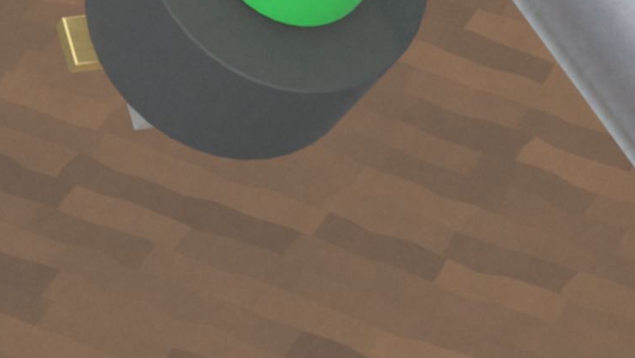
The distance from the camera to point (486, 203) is 2.37 m.
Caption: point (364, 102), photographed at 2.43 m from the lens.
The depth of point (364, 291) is 2.32 m.
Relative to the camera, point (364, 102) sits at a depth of 2.43 m.
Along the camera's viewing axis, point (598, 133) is 2.41 m out.
